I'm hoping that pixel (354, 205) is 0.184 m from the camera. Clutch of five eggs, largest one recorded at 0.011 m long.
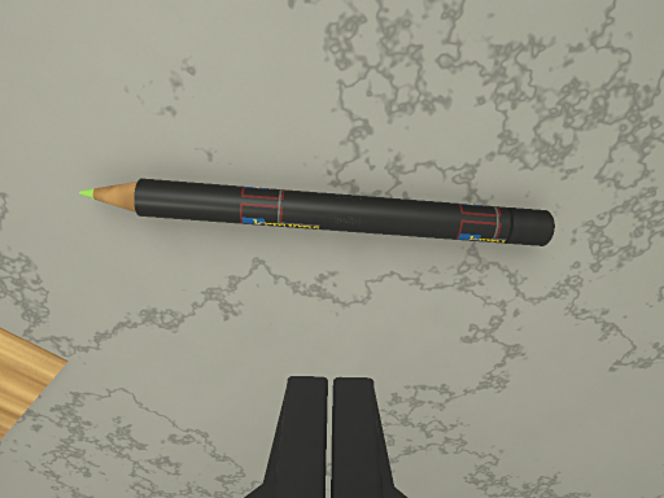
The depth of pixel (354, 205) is 0.145 m.
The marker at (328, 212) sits 0.144 m from the camera.
